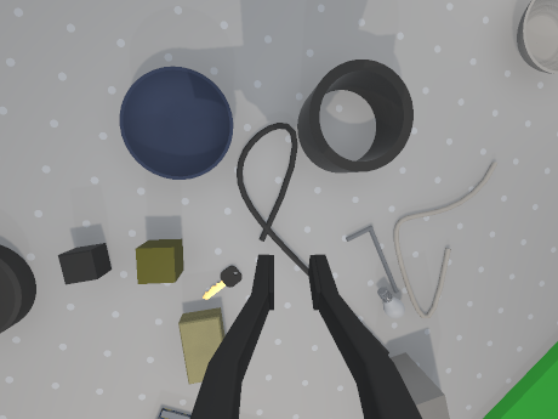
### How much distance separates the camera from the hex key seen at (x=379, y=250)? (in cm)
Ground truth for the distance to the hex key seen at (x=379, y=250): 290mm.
29

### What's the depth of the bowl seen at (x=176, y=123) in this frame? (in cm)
24.6

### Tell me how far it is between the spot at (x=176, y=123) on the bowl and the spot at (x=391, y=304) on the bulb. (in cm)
29.4

